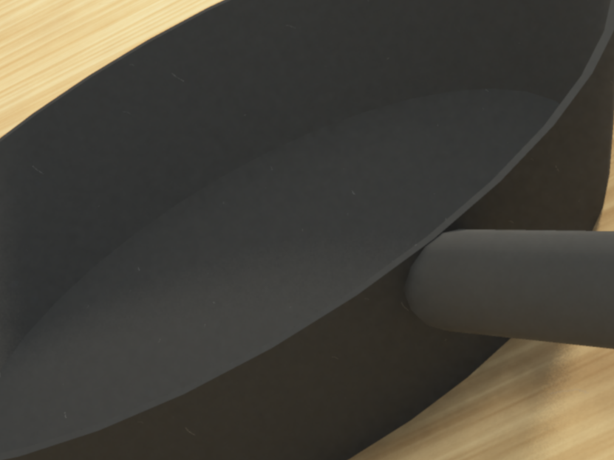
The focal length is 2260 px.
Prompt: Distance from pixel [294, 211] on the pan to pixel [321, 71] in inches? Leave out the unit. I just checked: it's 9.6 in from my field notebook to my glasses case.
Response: 2.4

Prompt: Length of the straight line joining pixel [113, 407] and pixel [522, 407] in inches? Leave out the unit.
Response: 5.3

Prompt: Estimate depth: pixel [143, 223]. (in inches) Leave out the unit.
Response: 26.9

